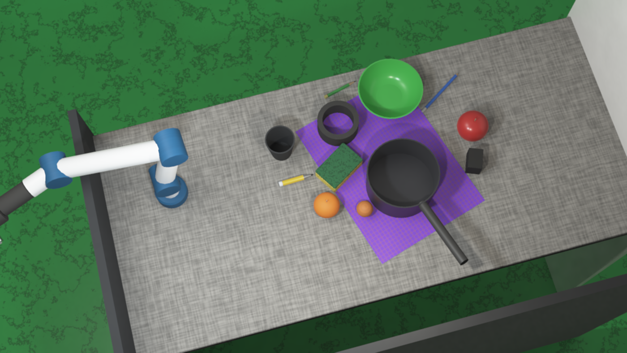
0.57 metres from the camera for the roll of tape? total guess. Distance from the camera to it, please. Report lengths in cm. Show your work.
Physical size ≈ 9.9 cm
Endpoints: (317, 123), (358, 123)
Size in pixels = 358 − 317 = 41 px
Focal length ≈ 880 px
Distance = focal length × physical size / size in pixels = 880 × 9.9 / 41 = 212.5 cm
